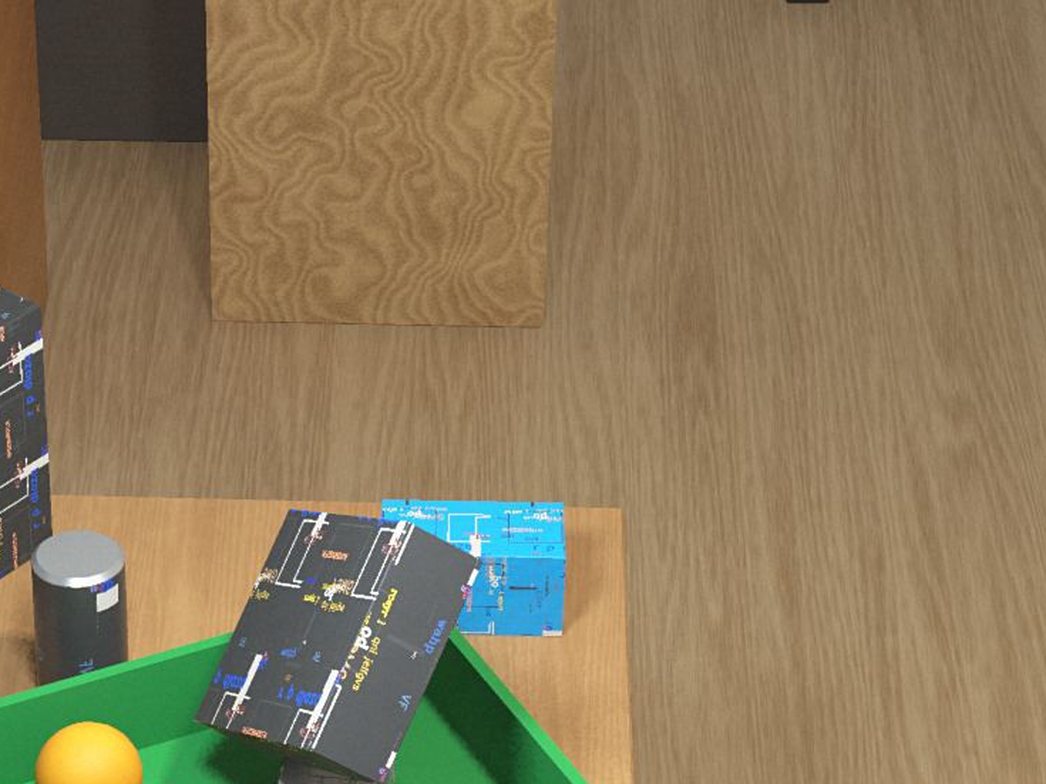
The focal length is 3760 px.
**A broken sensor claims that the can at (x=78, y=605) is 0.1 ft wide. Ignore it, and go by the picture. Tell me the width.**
It measures about 0.2 ft.

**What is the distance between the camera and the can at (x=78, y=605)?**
About 8.6 ft from the camera.

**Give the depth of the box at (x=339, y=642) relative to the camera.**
It's about 7.9 ft away.

